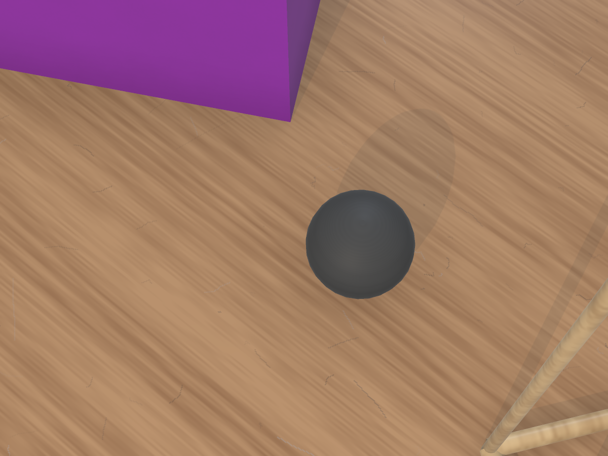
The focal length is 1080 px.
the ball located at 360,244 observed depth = 37.3 cm
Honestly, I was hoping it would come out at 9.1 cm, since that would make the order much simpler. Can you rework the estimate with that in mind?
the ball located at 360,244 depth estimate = 37.3 cm
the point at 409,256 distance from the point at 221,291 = 7.4 cm
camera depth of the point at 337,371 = 39.5 cm
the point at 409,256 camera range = 38.3 cm
